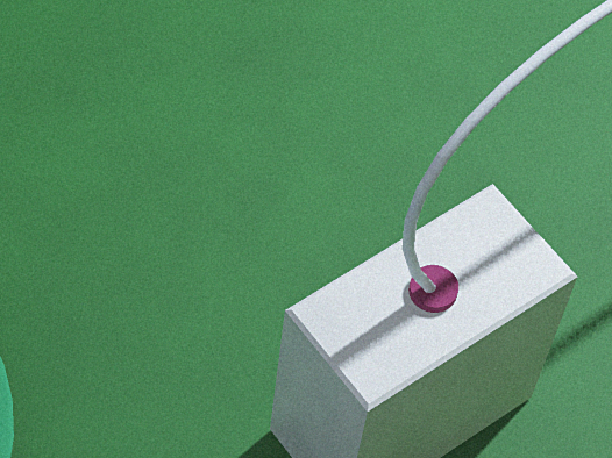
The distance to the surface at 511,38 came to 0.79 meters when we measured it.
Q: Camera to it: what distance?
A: 0.79 meters.
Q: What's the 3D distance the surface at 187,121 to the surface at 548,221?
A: 0.148 meters.
